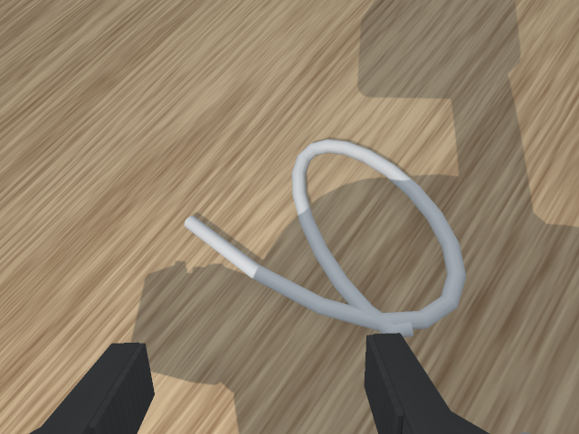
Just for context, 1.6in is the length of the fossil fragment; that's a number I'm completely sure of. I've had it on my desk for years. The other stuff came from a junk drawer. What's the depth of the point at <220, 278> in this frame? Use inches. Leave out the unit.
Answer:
6
